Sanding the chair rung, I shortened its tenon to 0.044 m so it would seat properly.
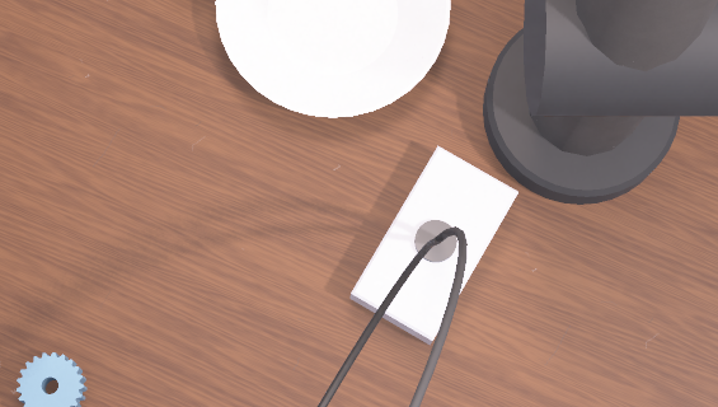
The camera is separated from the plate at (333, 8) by 1.261 m.
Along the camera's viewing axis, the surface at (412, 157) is 1.244 m out.
